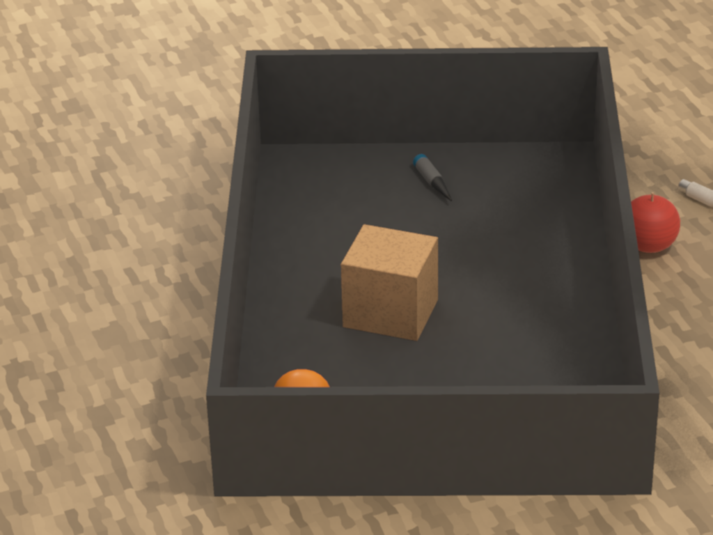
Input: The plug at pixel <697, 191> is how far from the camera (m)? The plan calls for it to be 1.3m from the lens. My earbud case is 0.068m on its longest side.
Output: 2.3m
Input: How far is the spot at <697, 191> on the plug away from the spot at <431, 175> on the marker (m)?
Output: 0.3m
